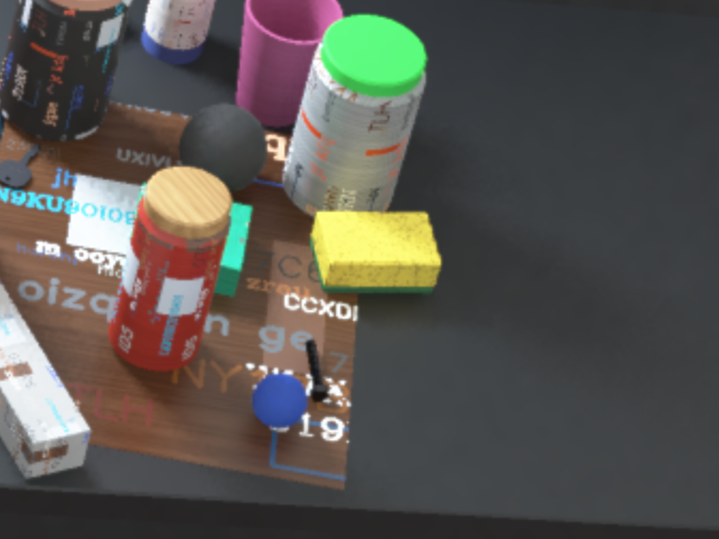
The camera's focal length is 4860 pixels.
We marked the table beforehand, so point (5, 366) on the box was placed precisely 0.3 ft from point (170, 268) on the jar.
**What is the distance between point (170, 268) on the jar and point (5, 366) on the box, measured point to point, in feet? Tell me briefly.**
I get 0.3 ft.

